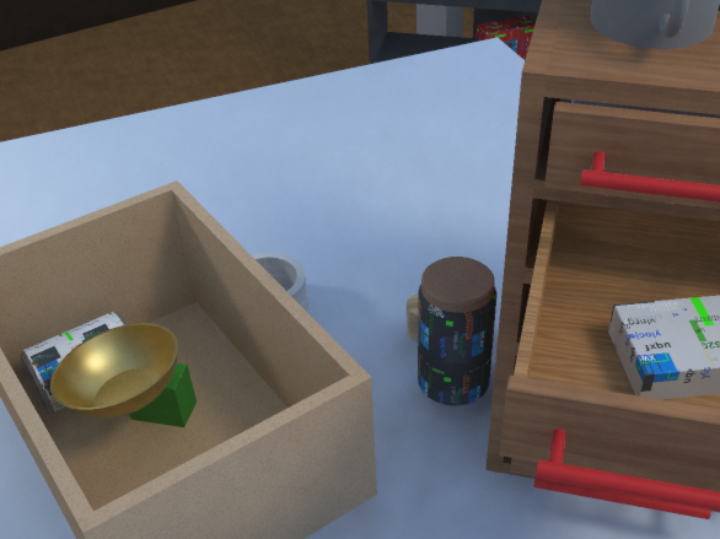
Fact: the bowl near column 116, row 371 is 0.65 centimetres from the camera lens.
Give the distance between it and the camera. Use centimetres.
I think there's been a mix-up: it looks like 91.3 centimetres, not 0.65 centimetres.
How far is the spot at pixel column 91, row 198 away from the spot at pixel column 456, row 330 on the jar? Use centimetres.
~65.4 centimetres
